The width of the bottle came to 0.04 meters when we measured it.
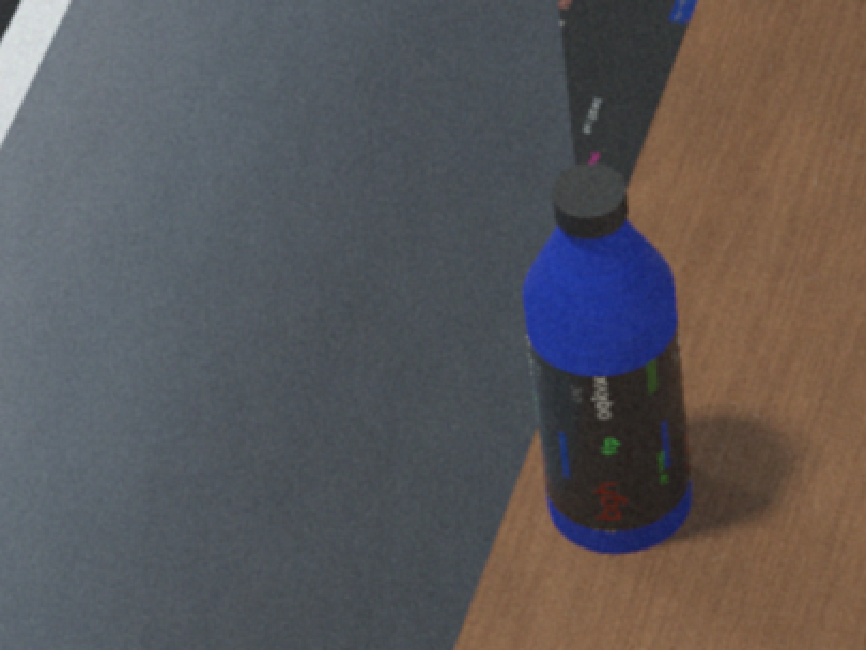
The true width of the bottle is 0.04 meters.
